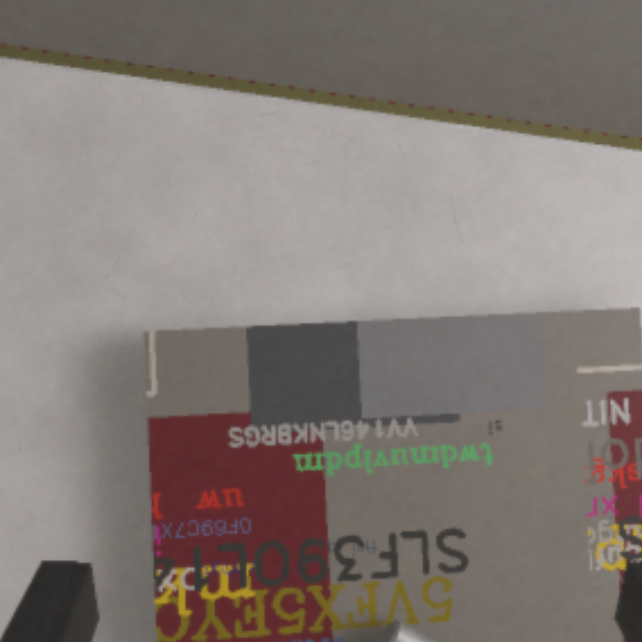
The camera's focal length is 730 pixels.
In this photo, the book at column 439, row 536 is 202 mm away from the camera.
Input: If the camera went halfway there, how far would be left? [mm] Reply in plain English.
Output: That comes to 101 mm.
